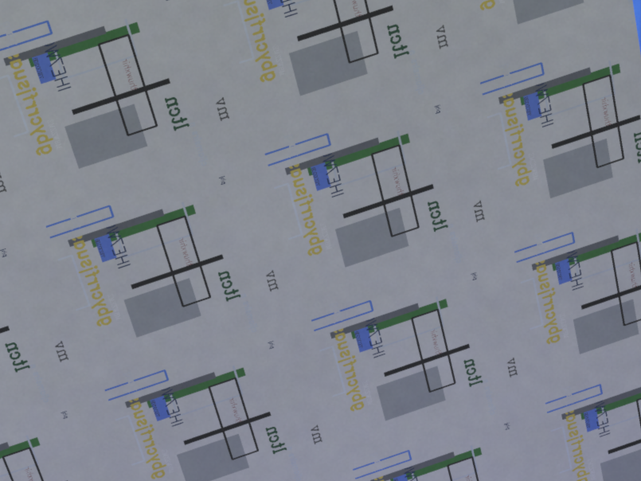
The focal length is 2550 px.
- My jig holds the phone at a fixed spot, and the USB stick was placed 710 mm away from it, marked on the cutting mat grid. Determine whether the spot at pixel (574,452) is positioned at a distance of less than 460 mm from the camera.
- No
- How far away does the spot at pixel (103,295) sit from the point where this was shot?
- 607 mm
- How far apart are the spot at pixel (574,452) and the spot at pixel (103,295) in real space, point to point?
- 147 mm
